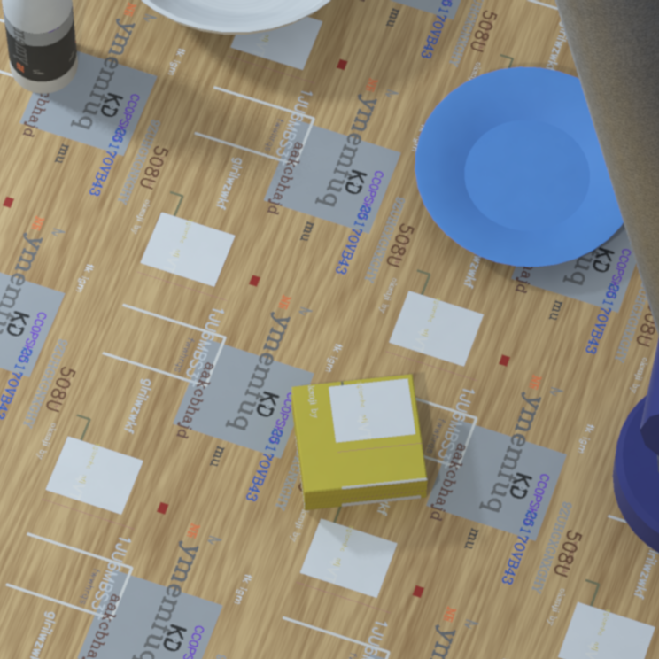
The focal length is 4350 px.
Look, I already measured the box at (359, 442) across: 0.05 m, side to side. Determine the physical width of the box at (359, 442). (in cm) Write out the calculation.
Physical size: about 5.0 cm (given)
There's nothing to calculate: the width is 5.0 cm.
